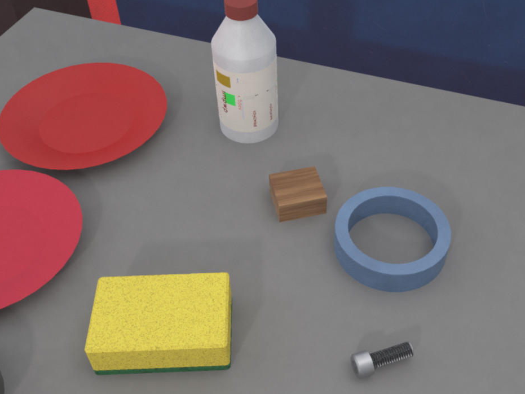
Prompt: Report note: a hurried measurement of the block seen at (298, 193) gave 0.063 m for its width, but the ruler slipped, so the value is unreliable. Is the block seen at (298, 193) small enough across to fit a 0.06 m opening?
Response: Yes

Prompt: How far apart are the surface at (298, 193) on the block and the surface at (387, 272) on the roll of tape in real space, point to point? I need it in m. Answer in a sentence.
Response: It's about 0.114 m.

